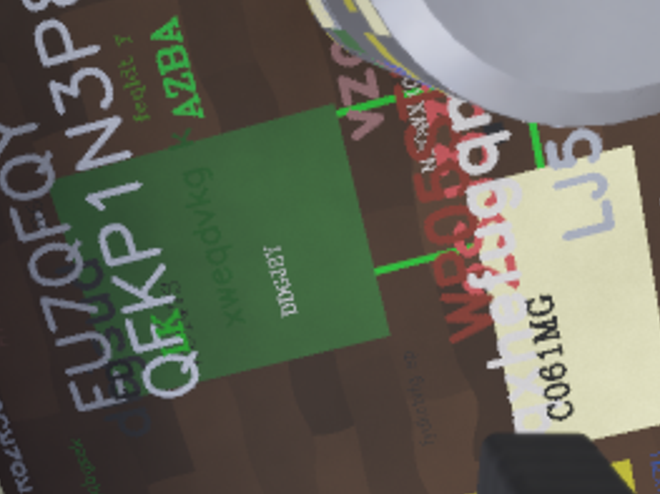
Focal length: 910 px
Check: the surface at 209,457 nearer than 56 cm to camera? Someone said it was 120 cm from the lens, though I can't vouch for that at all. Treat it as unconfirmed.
Yep

